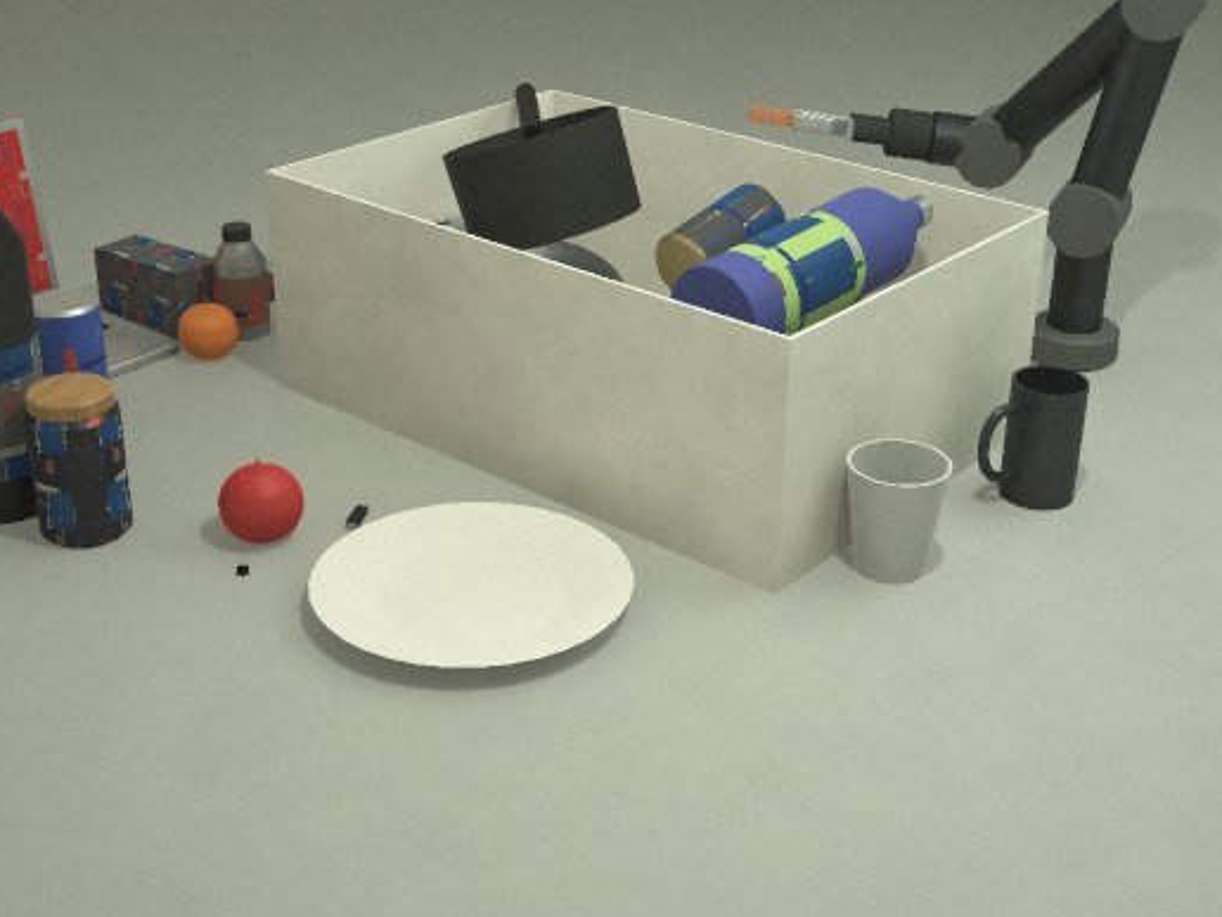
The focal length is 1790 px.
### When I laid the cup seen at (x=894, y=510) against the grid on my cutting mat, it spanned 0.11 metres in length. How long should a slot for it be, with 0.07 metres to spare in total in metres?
0.18 metres

